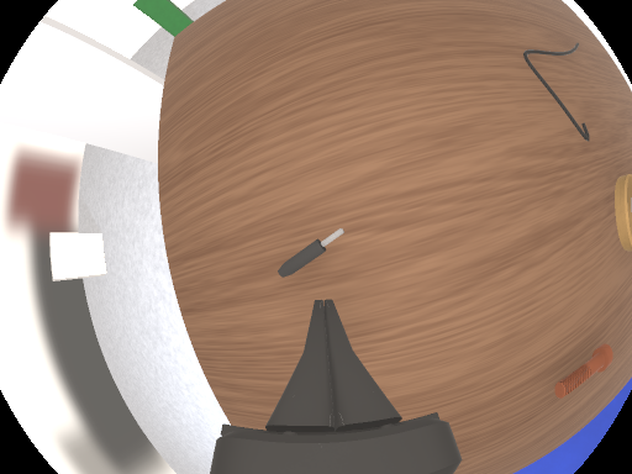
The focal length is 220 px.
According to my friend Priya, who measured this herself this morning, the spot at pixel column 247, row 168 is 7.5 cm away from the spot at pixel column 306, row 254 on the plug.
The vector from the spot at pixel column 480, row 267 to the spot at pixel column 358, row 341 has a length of 8.7 cm.
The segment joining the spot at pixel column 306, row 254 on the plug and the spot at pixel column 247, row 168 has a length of 7.5 cm.
